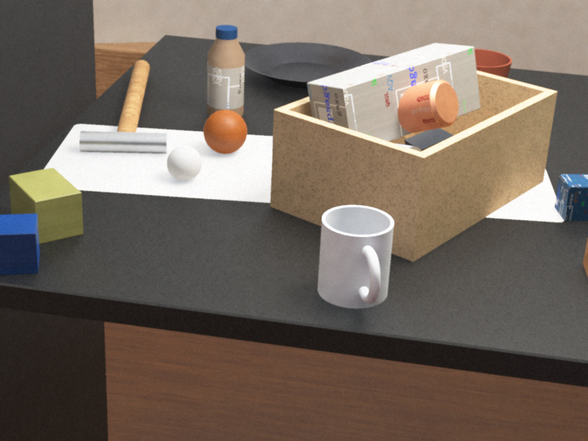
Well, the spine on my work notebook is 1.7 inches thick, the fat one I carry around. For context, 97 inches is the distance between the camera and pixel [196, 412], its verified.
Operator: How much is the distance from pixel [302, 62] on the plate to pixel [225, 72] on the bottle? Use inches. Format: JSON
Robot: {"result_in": 11.8}
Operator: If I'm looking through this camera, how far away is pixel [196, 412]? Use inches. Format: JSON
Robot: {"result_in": 97}
